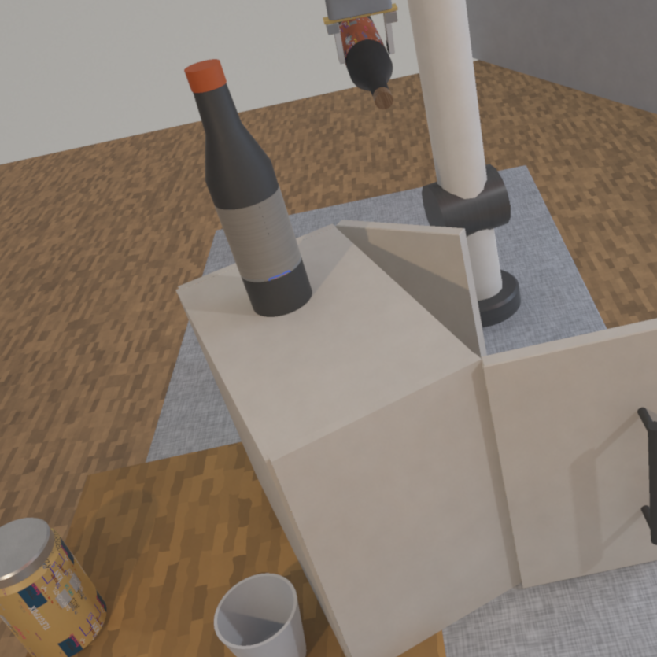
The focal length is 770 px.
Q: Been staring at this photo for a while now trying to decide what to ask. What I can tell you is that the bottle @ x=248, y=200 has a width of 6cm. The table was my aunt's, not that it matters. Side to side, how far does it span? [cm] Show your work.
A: Real span ≈ 6.0 cm, as given
So the width is 6.0 cm.
